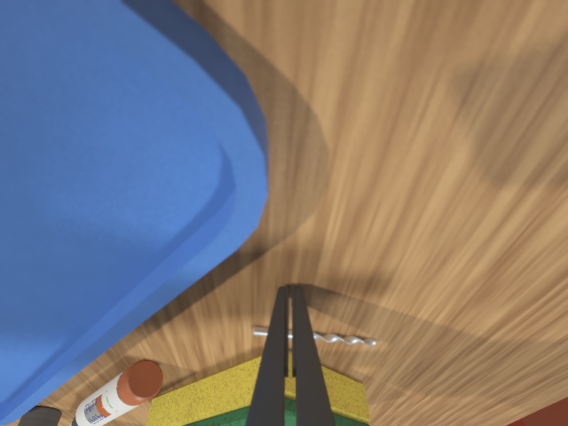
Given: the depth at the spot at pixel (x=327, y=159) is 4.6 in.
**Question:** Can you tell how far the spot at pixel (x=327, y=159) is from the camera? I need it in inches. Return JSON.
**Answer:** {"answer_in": 4.6}

